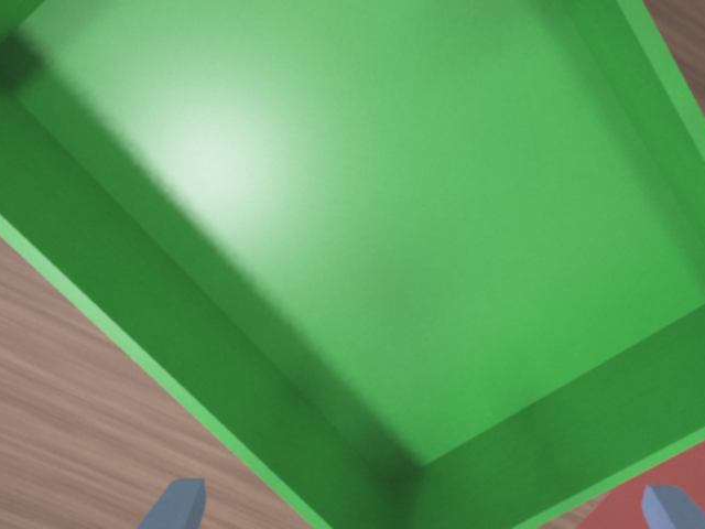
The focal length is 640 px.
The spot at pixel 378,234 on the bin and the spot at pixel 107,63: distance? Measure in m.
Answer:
0.127 m
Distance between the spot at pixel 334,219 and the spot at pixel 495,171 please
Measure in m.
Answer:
0.071 m
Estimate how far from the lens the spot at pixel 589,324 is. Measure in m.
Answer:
0.292 m
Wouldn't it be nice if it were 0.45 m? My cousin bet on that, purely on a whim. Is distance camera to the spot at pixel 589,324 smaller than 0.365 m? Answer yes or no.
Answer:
yes
